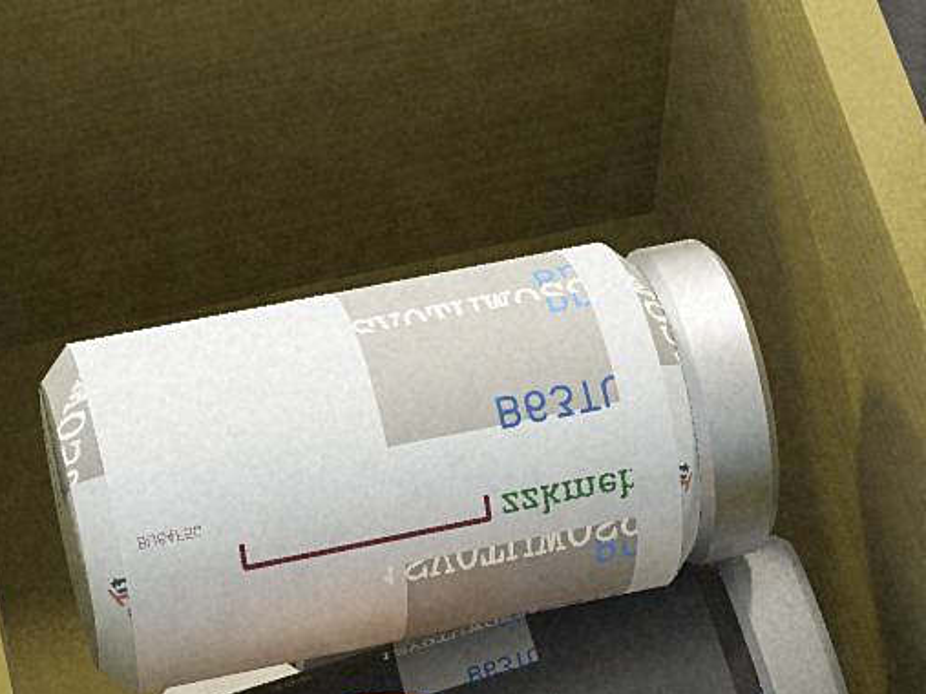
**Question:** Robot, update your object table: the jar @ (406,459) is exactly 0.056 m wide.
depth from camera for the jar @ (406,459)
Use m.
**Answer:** 0.535 m.

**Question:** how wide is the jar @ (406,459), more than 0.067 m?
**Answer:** No.

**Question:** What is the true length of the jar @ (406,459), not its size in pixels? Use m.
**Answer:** 0.115 m.

